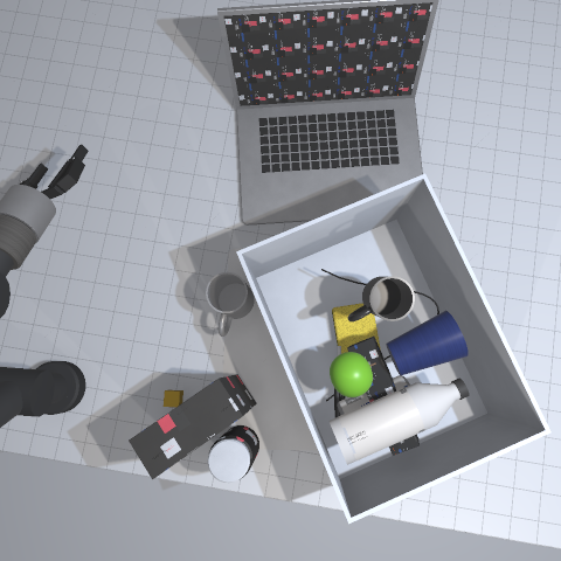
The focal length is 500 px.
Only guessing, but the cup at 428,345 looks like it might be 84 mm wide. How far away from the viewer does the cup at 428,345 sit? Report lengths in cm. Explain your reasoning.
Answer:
Actual span ~ 6.4 cm
Edge pixels: (416, 326), (436, 364)
Apparent span = sqrt((436 - 416)**2 + (364 - 326)**2) = 43 px
Distance = focal length * actual span / apparent span = 500 * 6.4 / 43 = 74.4 cm
